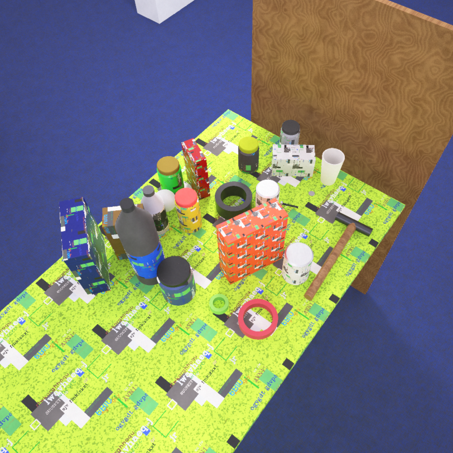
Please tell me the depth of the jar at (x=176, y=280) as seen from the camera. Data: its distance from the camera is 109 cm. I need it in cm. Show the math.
Distance ≈ 109.0 cm, as given
Answer: 109.0 cm
